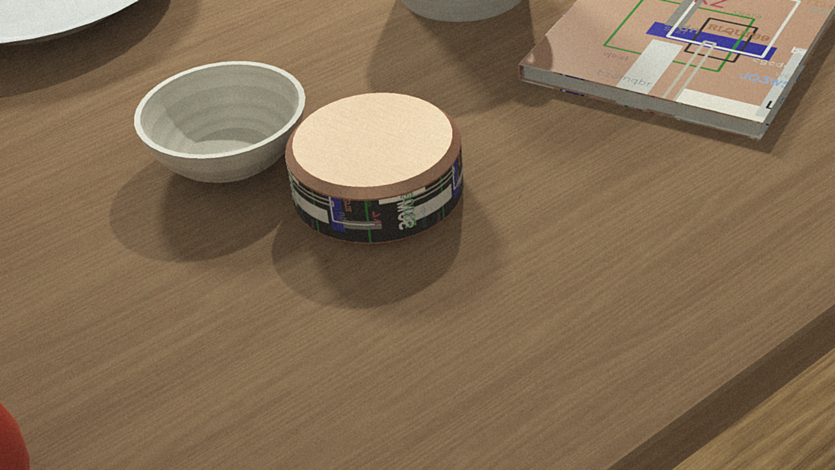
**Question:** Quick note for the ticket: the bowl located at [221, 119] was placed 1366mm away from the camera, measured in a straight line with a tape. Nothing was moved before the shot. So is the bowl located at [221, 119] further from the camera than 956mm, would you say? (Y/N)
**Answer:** Y

